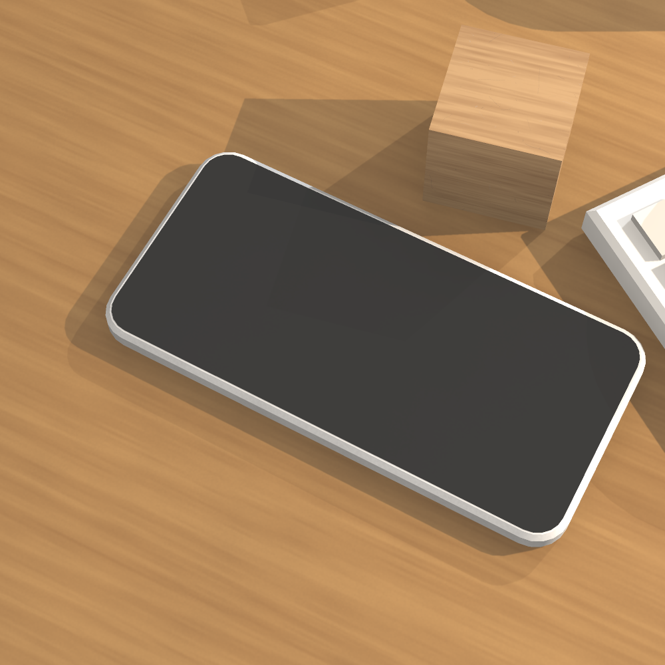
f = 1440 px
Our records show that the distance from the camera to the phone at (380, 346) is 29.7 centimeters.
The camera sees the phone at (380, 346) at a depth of 29.7 centimeters.
